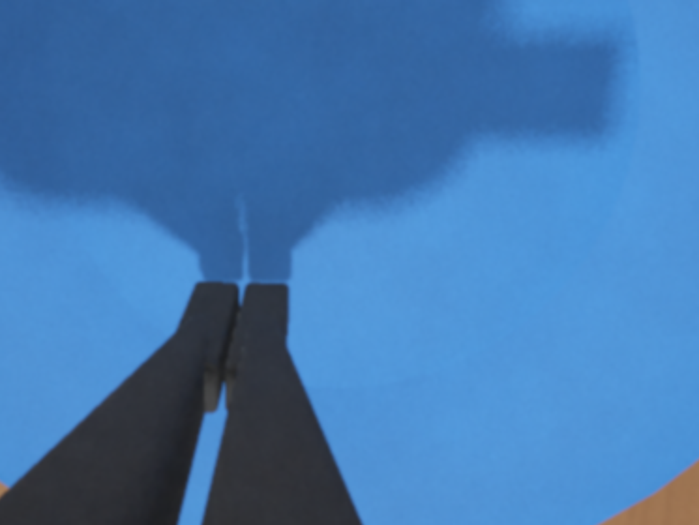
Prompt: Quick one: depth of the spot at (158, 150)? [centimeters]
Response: 14.8 cm

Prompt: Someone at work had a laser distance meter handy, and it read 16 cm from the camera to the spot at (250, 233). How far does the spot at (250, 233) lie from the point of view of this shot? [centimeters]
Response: 16 cm

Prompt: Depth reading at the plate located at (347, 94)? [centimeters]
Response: 14.9 cm

